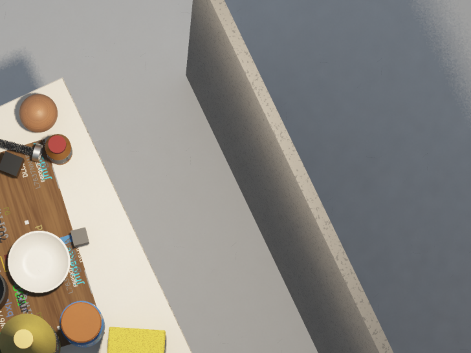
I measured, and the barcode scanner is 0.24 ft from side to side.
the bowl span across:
0.3 ft
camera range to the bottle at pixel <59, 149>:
11 ft
